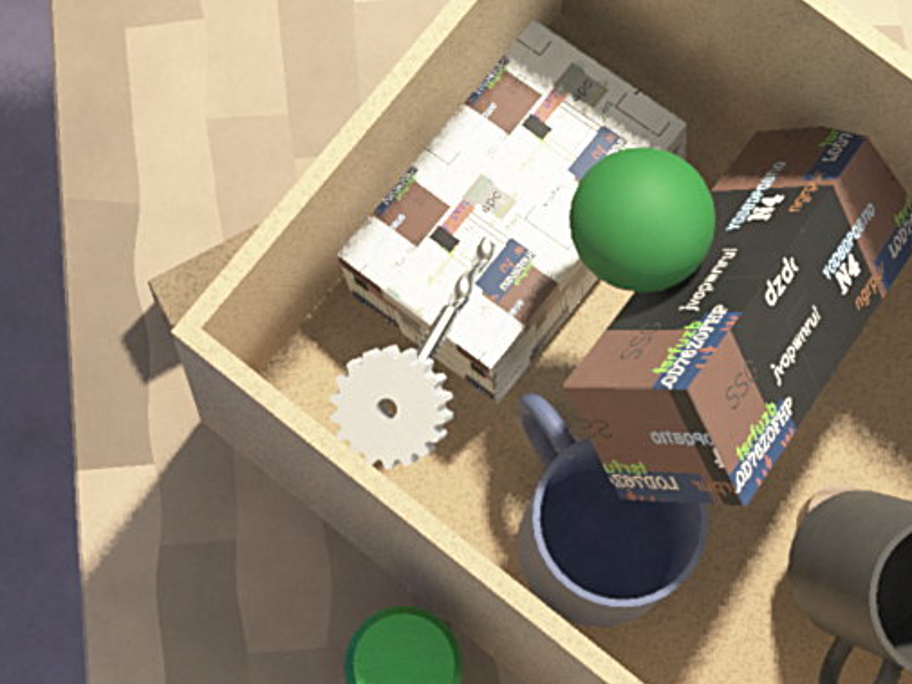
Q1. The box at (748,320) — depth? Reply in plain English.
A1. Close to 42.2 inches.

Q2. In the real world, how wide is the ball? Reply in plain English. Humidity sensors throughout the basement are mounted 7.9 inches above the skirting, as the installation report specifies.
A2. That'd be about 2.5 inches.

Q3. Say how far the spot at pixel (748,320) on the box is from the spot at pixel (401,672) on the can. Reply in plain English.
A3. About 8.6 inches apart.

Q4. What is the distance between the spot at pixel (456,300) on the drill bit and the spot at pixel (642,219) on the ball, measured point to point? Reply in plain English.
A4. Around 5.1 inches, point to point.

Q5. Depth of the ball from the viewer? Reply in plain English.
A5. About 42.4 inches.

